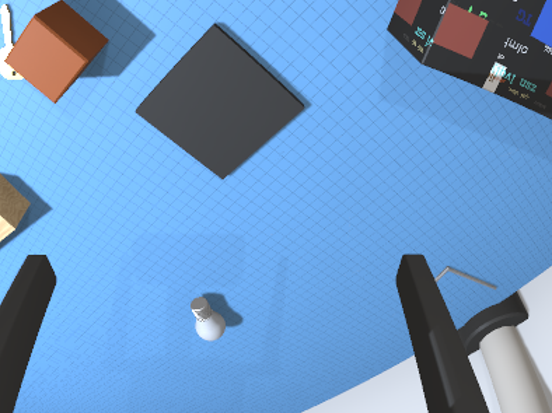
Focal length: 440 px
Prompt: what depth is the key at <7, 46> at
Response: 240 millimetres.

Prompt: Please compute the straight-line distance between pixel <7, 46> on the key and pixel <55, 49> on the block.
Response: 68 millimetres.

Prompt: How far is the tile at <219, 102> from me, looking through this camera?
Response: 275 millimetres.

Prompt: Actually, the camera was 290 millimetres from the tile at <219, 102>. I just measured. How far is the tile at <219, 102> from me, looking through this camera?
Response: 290 millimetres.

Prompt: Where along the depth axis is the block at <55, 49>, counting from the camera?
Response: 221 millimetres.

